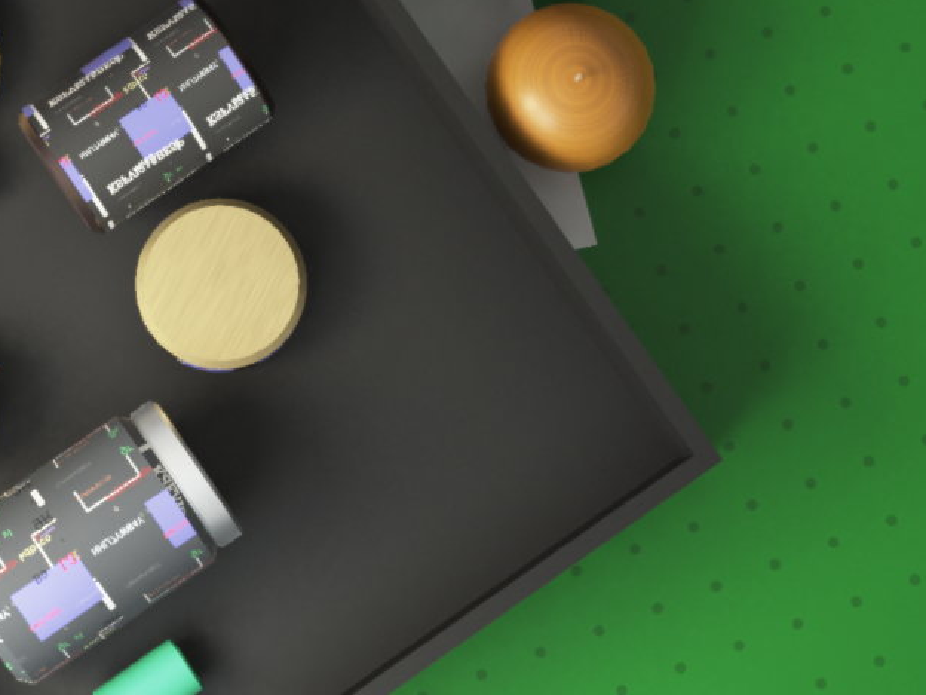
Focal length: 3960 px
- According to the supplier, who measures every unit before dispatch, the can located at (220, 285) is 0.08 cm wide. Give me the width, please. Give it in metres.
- Roughly 0.08 m. The 0.08 cm figure must have the wrong number or unit.
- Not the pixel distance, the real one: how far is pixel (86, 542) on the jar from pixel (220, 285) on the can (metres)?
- 0.15 m
